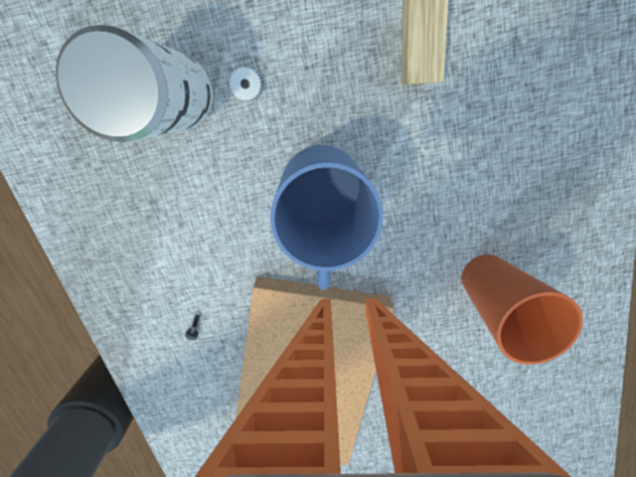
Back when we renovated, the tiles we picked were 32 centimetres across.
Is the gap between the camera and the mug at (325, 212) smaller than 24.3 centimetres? No.
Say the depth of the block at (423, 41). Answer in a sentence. It's about 30.1 centimetres away.
